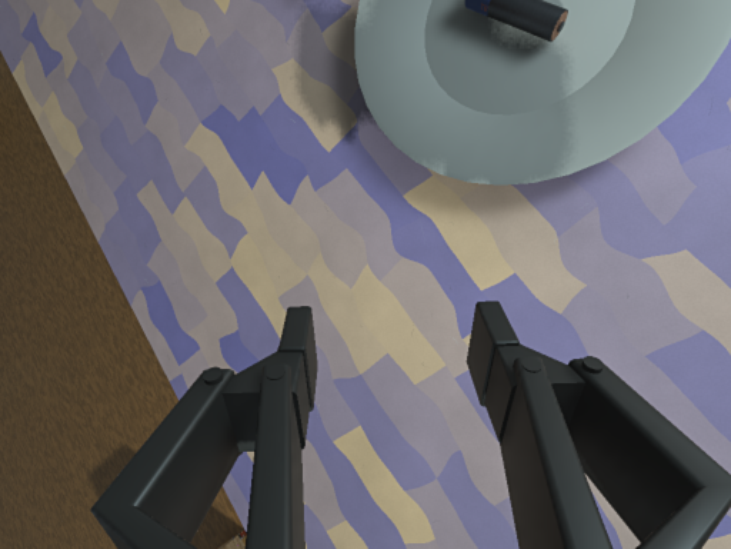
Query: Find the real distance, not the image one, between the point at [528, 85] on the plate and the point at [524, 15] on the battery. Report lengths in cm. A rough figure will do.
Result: around 3 centimeters
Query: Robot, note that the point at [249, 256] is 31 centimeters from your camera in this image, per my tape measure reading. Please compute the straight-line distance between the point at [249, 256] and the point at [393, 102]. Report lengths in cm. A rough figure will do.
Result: around 15 centimeters
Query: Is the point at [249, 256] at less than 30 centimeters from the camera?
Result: no
